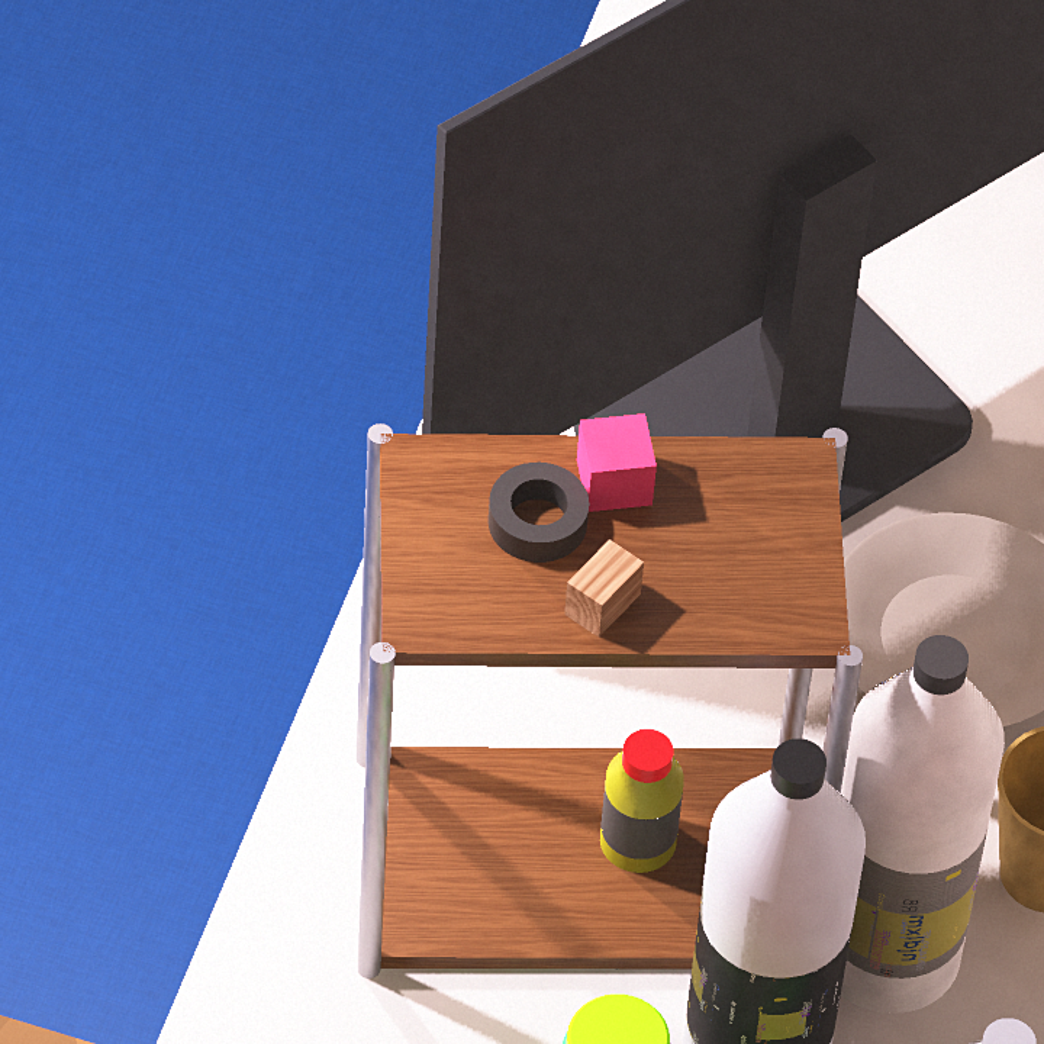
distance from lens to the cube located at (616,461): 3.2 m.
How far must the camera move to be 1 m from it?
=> 2.2 m
